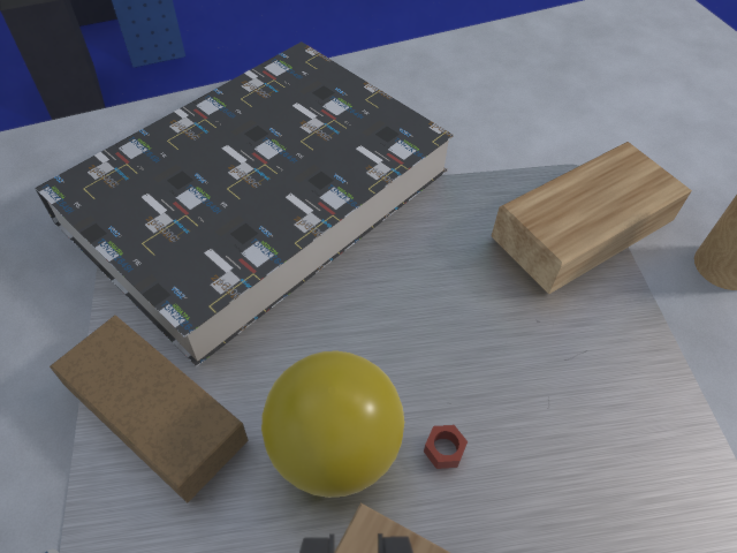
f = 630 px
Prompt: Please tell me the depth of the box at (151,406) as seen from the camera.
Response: 26.4 centimeters

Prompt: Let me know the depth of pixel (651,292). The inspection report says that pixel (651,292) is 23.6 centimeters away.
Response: 23.6 centimeters

